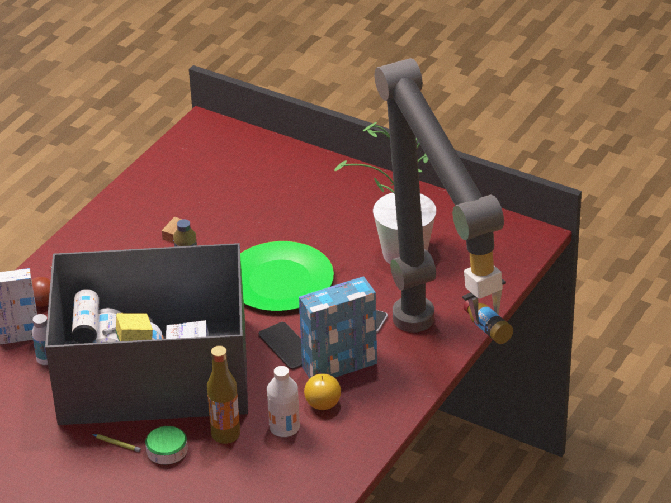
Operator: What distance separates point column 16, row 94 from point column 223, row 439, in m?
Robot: ~2.59 m
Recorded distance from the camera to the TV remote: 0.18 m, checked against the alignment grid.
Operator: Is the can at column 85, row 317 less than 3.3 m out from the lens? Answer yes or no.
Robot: no
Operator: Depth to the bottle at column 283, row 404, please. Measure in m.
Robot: ~4.13 m
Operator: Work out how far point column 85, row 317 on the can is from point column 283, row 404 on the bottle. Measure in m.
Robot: ~0.48 m
